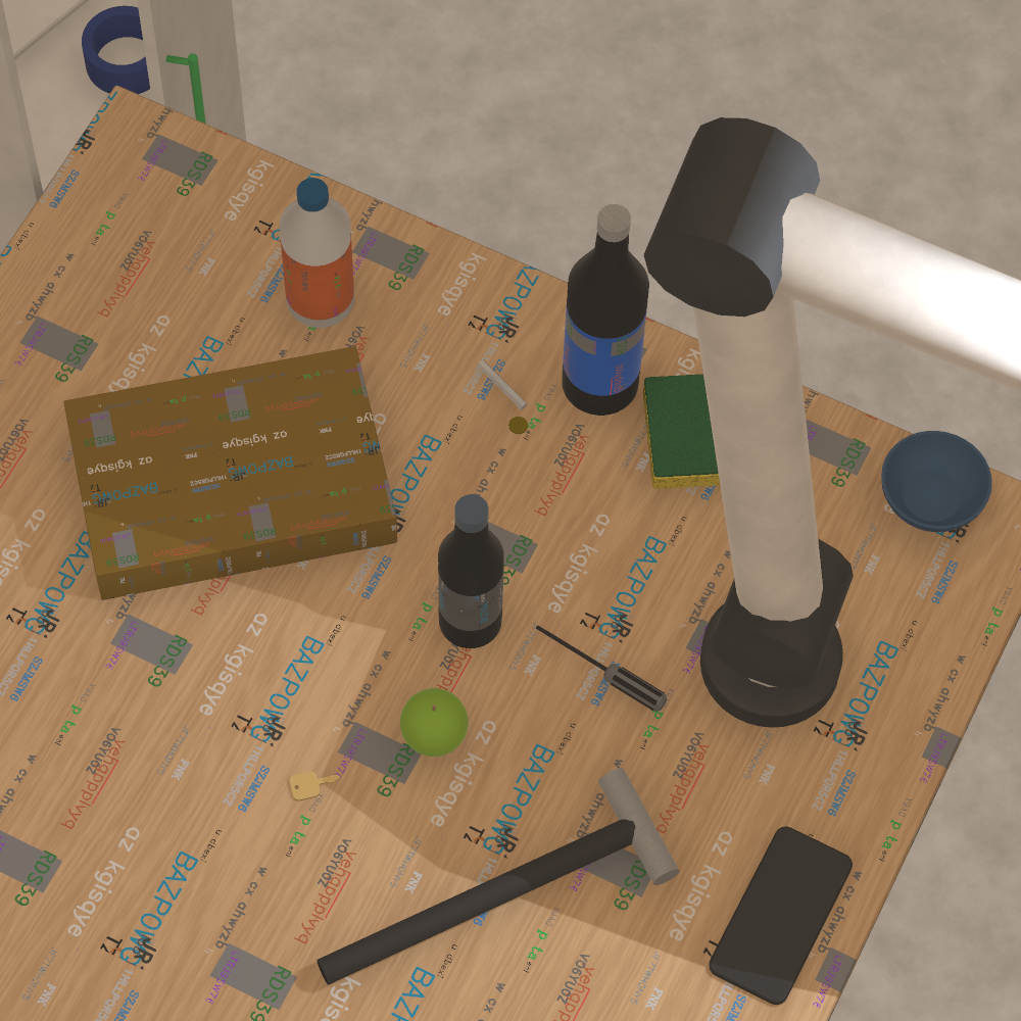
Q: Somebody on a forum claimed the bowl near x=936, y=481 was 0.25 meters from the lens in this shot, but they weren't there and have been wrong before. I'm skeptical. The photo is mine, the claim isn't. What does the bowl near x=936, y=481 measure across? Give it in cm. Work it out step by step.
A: Distance ~ 302.5 cm
Edge pixels: (882, 481), (991, 481)
Span in pixels = 991 - 882 = 109 px
Focal length ~ 3140 px
Real span = distance * span in pixels / focal length = 302.5 * 109 / 3140 = 10.5 cm
